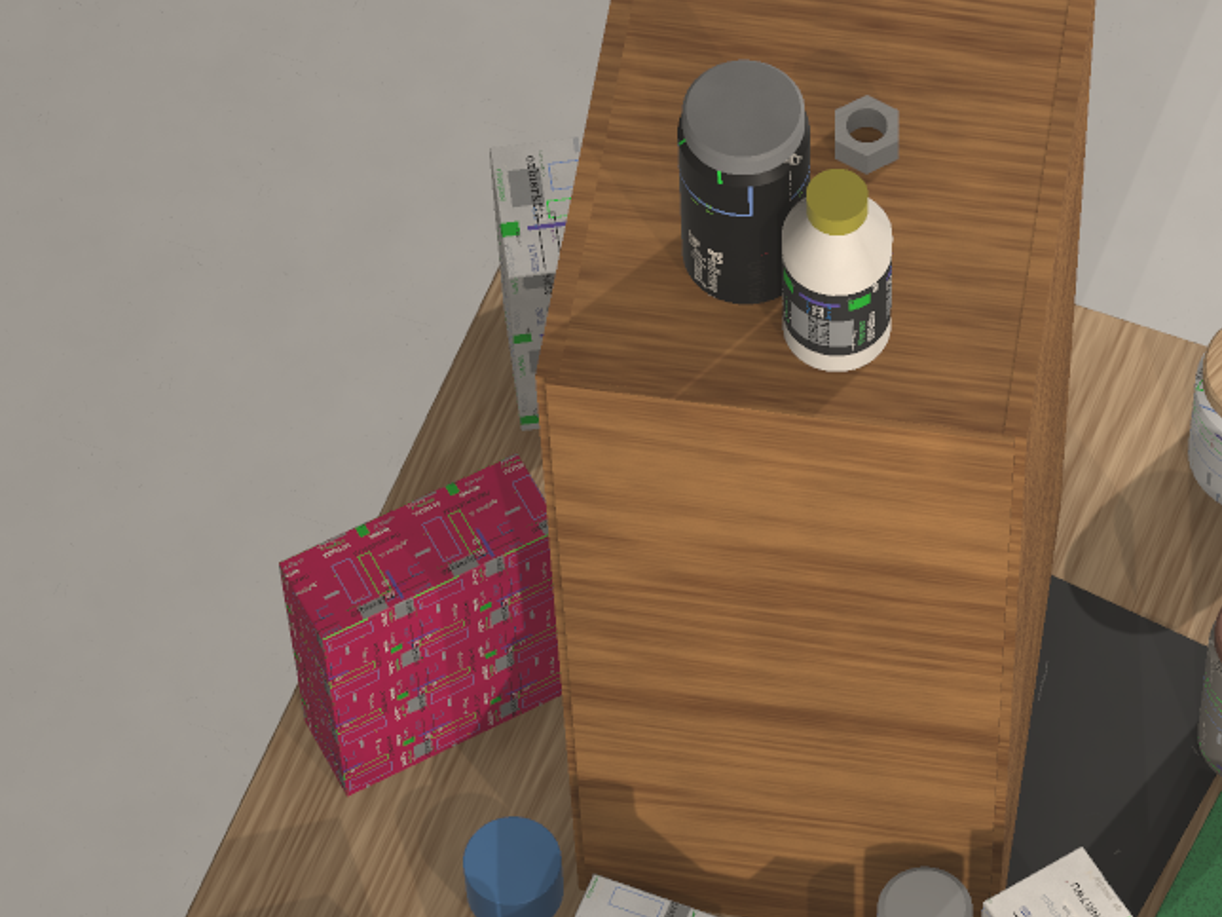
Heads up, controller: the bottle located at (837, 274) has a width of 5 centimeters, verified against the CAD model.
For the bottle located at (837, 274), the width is 5 centimeters.
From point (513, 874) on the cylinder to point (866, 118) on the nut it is 58 centimeters.
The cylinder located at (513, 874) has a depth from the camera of 318 centimeters.
